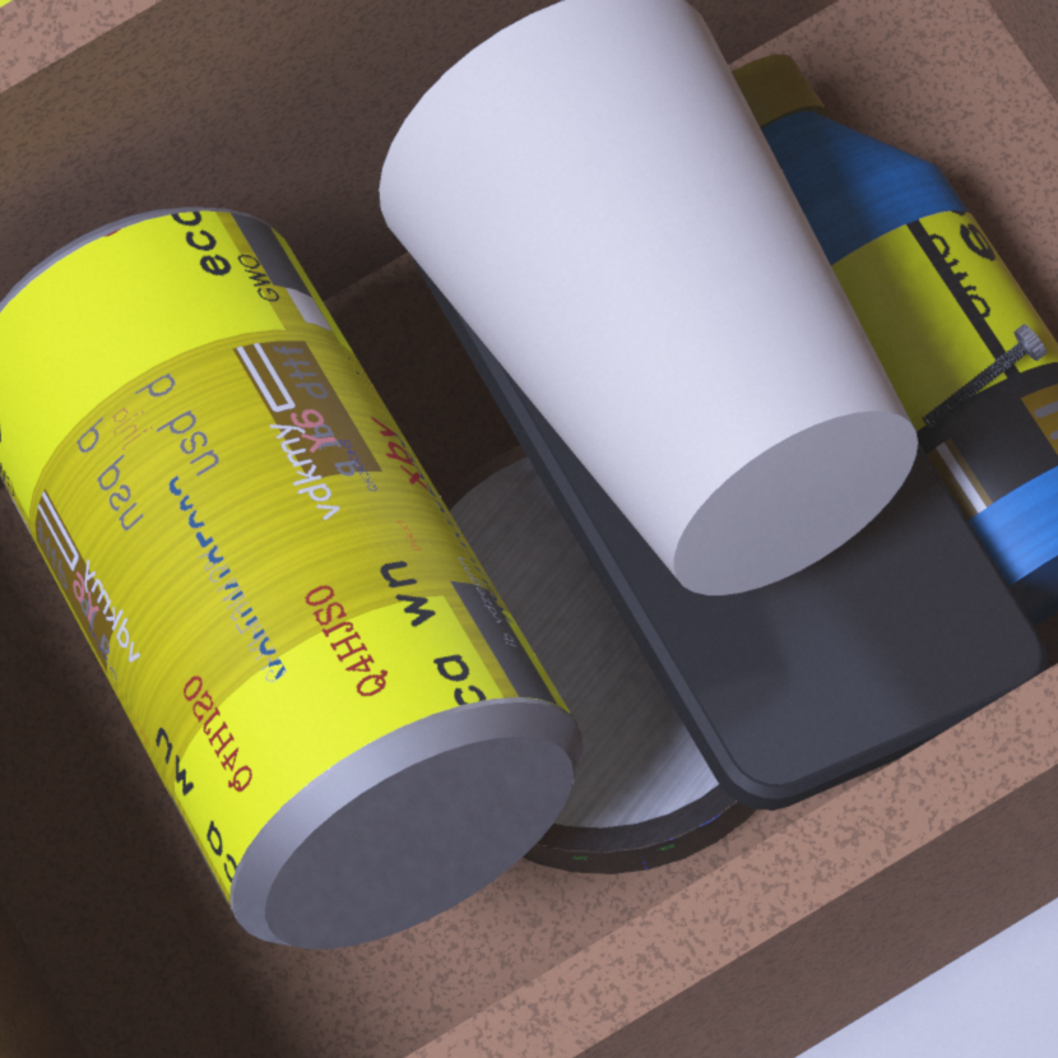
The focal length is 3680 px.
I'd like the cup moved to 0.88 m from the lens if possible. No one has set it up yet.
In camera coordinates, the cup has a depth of 0.62 m.
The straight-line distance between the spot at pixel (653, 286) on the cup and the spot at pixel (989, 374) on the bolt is 0.11 m.
